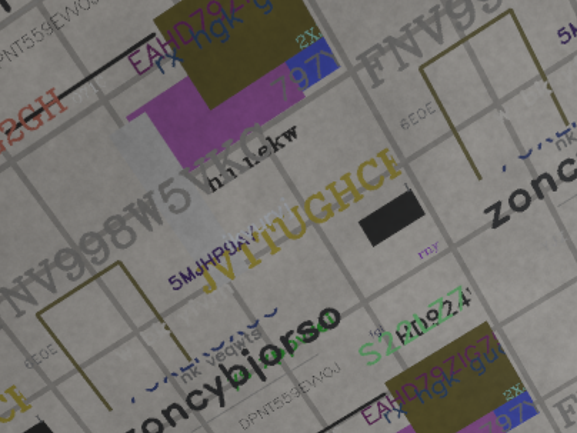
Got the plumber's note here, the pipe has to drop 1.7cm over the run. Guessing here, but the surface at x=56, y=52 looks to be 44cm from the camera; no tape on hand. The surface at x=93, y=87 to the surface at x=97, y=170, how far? 2.7cm
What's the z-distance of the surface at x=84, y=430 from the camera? 28.8cm
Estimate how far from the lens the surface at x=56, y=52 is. 25.3cm
